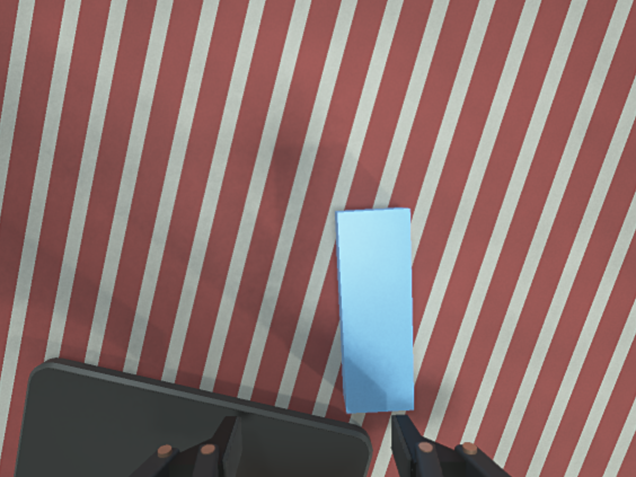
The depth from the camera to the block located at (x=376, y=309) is 15.3 centimetres.
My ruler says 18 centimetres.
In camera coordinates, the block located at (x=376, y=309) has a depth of 18 centimetres.
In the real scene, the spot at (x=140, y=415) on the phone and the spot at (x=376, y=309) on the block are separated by 13.5 centimetres, point to point.
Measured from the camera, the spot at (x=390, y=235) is 17.6 centimetres away.
